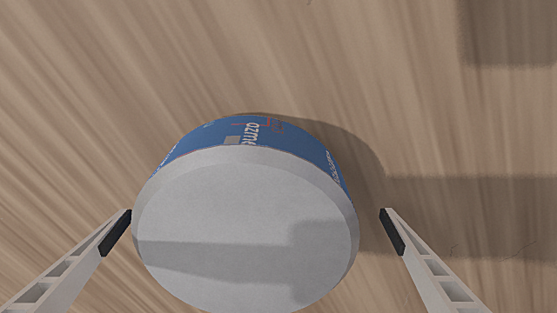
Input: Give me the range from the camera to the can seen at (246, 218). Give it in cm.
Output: 10
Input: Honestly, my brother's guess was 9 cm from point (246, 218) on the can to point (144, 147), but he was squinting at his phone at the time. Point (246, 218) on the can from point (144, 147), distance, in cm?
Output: 6
